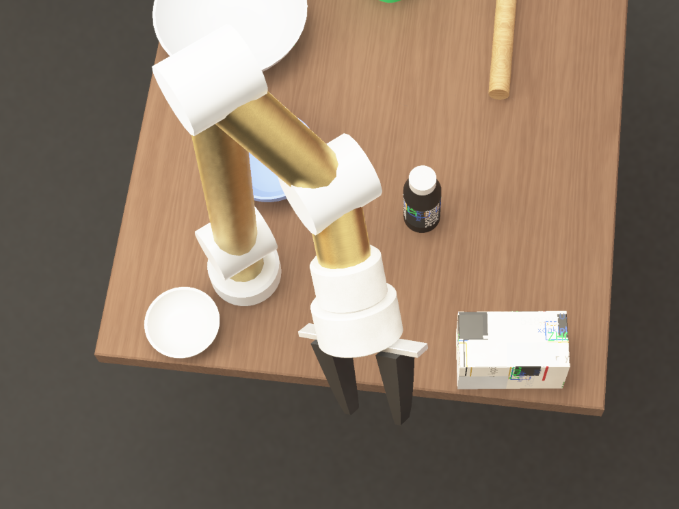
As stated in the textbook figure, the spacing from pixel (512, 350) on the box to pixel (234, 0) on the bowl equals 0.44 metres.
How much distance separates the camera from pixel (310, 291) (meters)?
1.17 metres
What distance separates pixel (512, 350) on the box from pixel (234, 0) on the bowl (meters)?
0.44 metres
